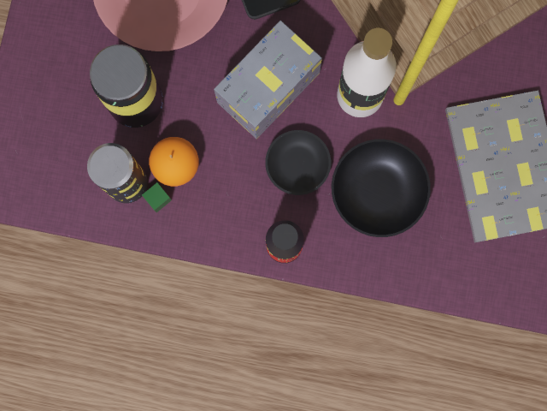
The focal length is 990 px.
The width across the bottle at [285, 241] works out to 0.04m.
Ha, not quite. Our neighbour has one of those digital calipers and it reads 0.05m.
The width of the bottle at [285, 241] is 0.05m.
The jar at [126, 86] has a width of 0.08m.
